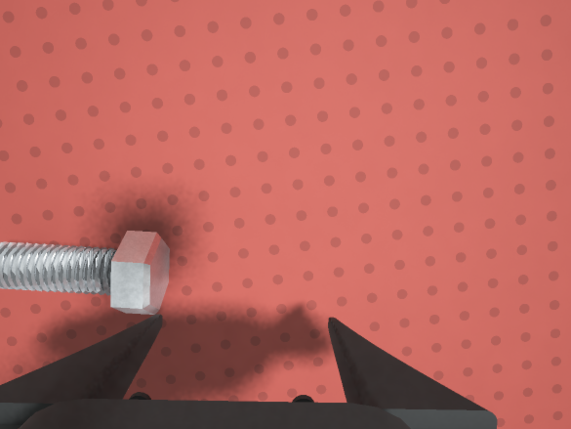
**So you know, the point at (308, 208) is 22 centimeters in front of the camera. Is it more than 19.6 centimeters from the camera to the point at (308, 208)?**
Yes.

